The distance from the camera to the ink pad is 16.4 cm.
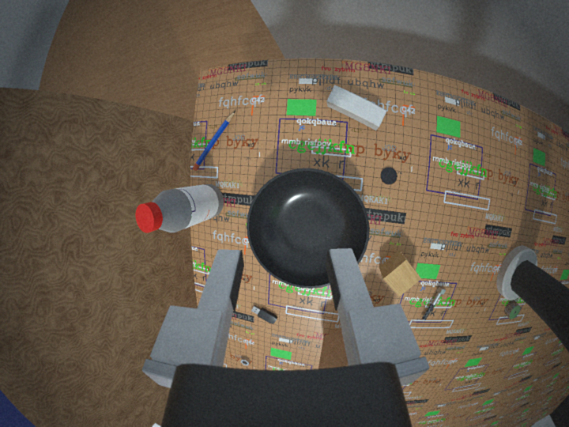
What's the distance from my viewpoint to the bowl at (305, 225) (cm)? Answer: 28.5
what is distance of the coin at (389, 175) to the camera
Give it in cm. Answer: 24.9
